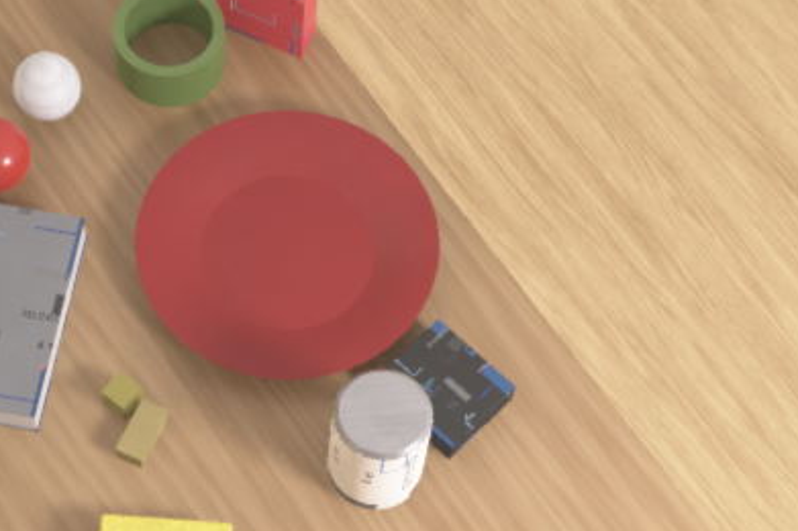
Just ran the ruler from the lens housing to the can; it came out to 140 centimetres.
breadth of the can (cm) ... 7
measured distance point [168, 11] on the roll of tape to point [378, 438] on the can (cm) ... 46
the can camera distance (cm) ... 140
